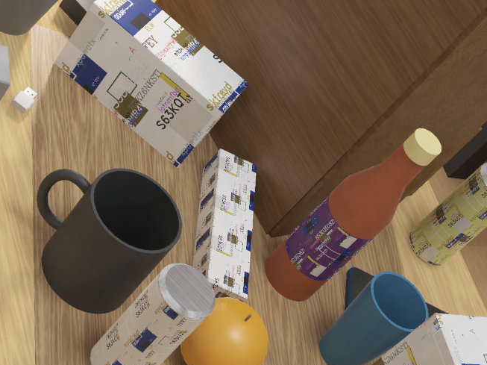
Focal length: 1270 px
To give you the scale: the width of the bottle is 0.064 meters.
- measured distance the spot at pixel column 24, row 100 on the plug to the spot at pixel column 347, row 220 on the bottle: 0.36 meters
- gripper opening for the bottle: 0.064 meters
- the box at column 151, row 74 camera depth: 1.355 meters
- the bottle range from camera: 1.286 meters
